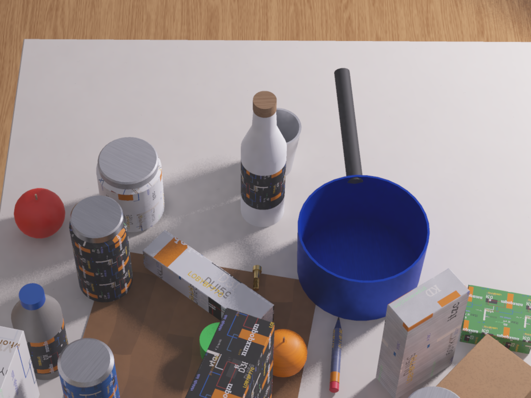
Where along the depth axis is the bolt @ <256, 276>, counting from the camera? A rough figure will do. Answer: ~6 feet
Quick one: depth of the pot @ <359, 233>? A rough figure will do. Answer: ~6 feet
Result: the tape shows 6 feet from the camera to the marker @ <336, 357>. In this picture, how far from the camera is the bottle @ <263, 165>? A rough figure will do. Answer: ~6 feet
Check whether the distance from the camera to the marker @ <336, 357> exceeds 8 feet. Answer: no
